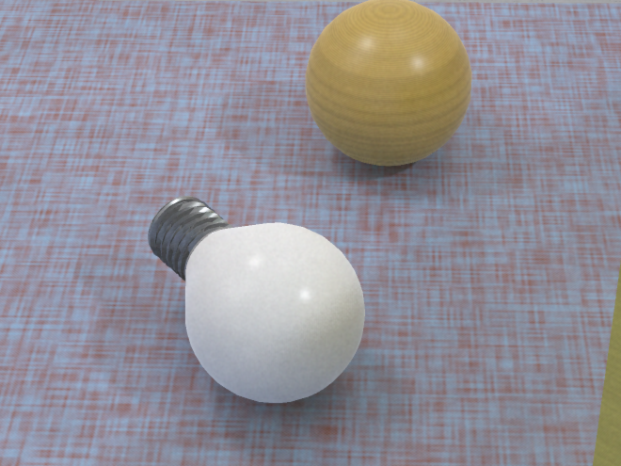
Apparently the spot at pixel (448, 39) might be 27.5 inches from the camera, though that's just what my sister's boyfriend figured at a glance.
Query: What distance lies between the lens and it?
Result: 23 inches
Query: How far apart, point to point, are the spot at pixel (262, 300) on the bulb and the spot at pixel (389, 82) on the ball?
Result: 5.3 inches
